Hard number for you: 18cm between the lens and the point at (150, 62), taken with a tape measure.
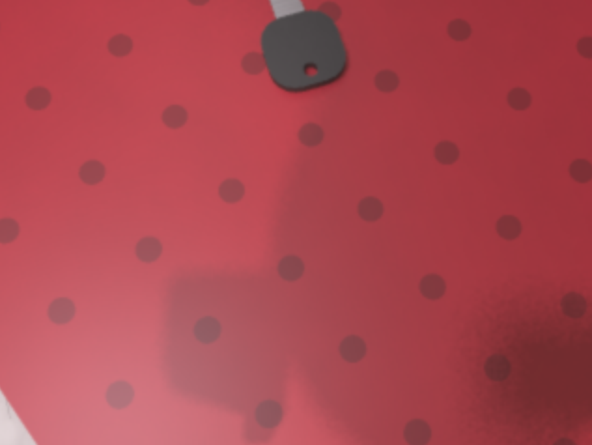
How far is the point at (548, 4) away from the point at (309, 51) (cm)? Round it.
7
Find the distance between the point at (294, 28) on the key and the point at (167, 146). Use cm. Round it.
4
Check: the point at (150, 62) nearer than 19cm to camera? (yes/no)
yes
